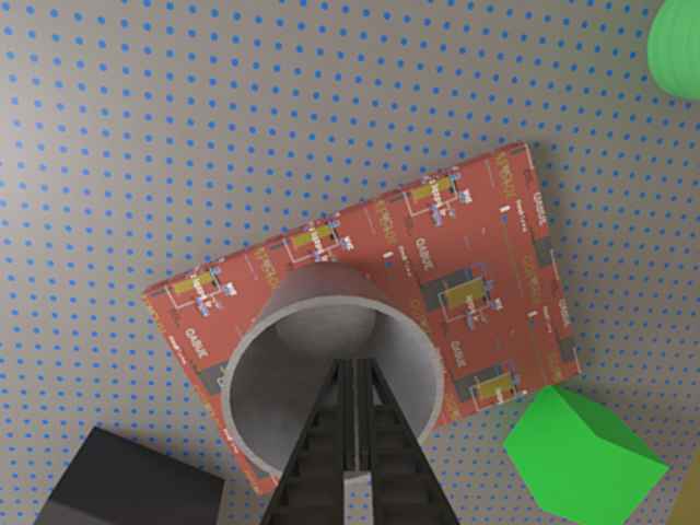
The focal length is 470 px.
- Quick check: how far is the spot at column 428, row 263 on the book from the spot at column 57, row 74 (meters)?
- About 0.2 m.
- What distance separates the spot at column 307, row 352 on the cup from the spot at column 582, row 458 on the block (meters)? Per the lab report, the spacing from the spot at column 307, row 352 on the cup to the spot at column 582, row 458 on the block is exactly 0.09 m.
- 0.09 m.
